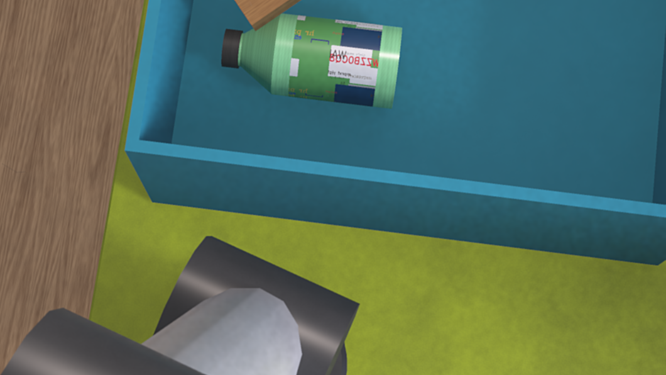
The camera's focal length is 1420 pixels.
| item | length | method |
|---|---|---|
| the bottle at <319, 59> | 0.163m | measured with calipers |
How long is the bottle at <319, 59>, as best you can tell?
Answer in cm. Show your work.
Physical span = 16.3 cm (from the question)
There's nothing to calculate: the length is 16.3 cm.
